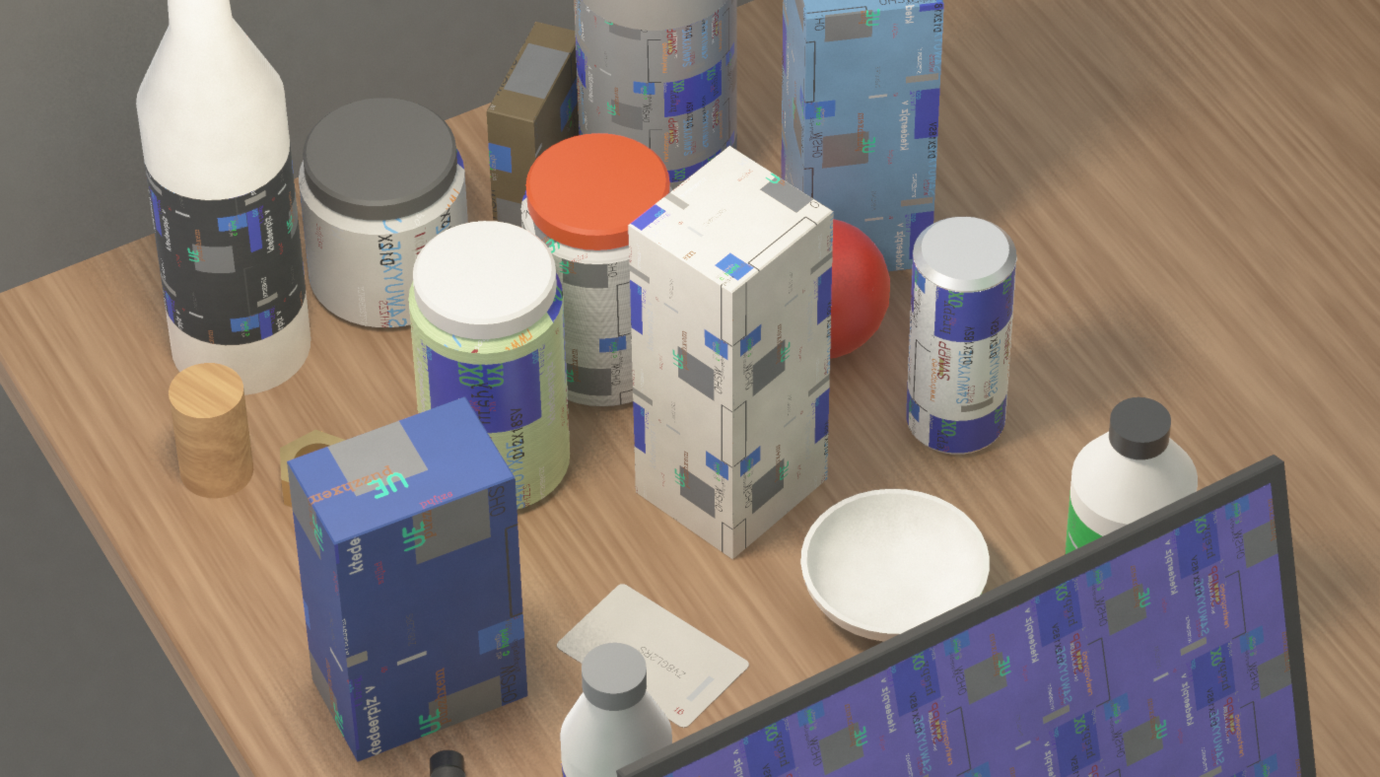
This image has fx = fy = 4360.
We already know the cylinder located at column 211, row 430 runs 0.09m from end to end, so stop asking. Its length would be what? 0.09m
